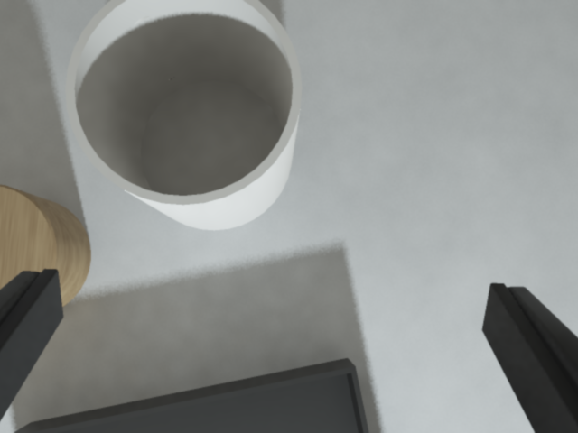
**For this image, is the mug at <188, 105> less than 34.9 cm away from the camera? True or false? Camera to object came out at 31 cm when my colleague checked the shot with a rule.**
True

